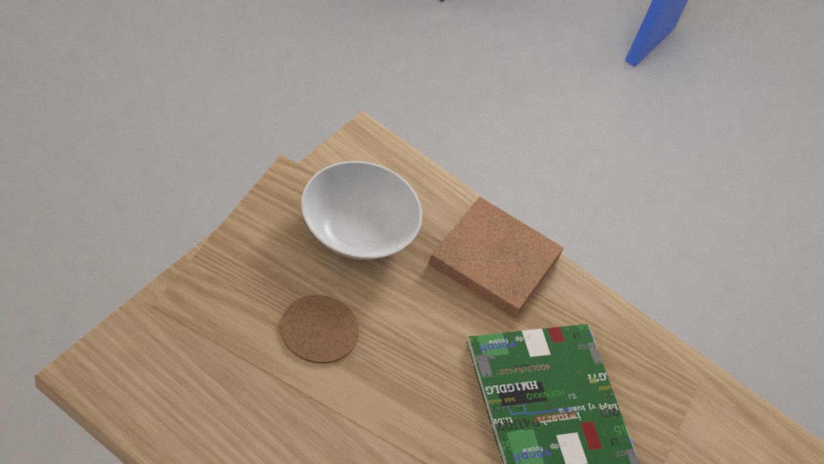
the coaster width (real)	0.09 m
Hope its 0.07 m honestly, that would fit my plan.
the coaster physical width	0.09 m
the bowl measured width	0.15 m
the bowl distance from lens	1.61 m
